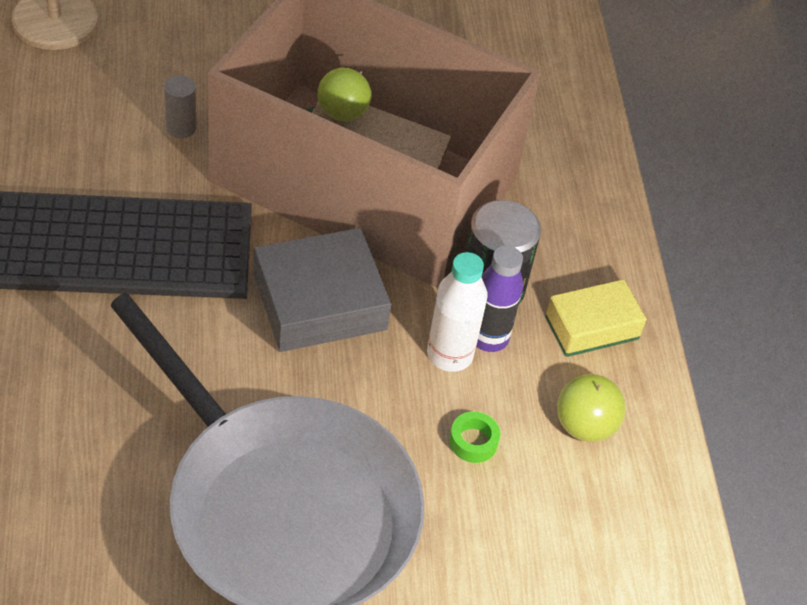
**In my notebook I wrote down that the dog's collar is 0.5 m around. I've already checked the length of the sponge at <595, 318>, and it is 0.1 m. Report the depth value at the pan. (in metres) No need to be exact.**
1.5 m

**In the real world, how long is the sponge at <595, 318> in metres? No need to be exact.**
0.1 m

